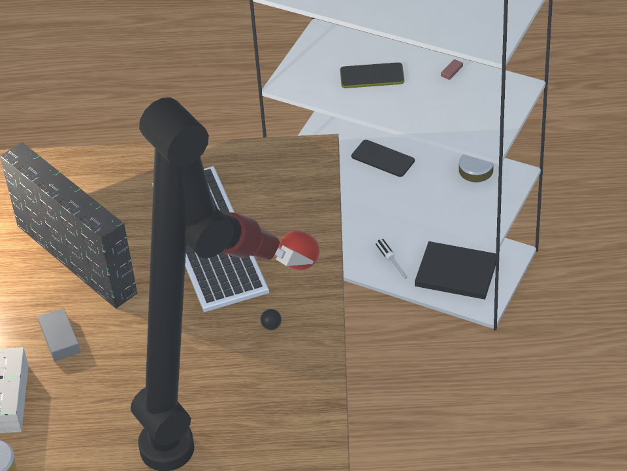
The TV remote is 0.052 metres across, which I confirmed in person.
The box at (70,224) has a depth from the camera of 3.33 metres.
